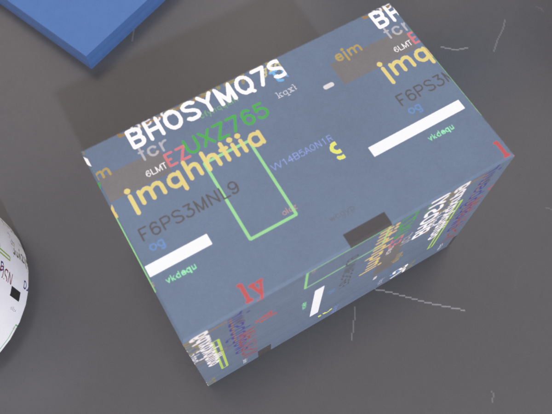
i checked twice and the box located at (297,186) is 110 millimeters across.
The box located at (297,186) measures 110 millimeters across.
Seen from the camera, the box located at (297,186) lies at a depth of 190 millimeters.
